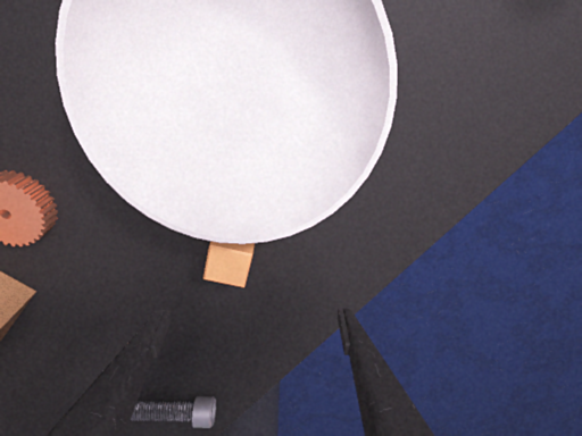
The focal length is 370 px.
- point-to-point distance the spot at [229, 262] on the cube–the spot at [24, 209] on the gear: 13.3 cm
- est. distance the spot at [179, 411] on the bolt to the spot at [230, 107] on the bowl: 26.4 cm
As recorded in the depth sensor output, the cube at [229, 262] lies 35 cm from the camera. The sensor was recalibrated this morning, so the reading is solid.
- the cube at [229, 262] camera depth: 35 cm
